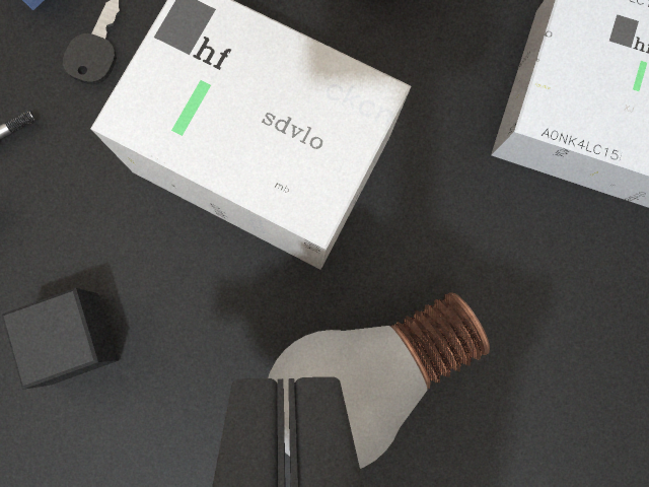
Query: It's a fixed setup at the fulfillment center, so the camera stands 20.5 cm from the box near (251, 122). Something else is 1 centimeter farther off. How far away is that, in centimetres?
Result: 21.5
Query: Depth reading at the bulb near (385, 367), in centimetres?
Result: 20.7
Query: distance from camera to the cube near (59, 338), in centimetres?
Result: 21.7
